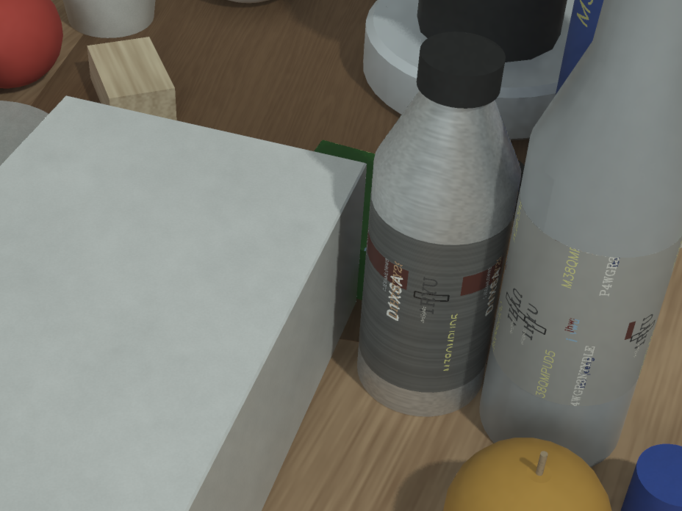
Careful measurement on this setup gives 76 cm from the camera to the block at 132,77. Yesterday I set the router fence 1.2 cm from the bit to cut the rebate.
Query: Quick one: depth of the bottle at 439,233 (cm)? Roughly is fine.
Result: 50
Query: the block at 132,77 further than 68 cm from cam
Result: yes
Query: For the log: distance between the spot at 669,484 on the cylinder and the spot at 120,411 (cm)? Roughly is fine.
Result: 25
